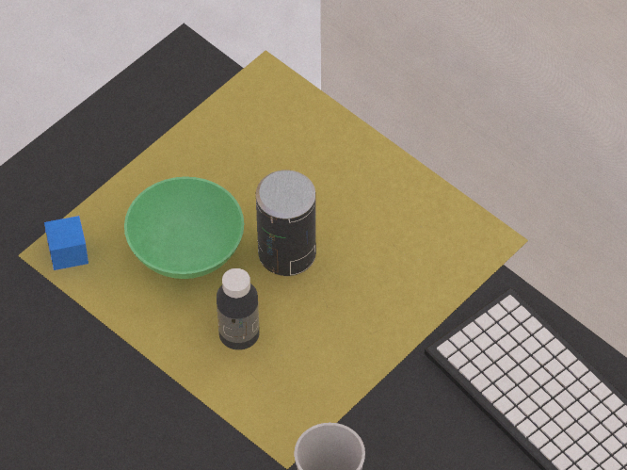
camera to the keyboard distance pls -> approx. 2.66 meters
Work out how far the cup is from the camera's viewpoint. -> approx. 2.61 meters
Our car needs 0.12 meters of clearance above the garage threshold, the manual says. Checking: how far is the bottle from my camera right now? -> approx. 2.63 meters
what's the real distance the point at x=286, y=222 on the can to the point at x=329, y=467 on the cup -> approx. 0.28 meters
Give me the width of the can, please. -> approx. 0.06 meters
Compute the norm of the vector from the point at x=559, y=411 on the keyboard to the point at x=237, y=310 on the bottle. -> approx. 0.37 meters
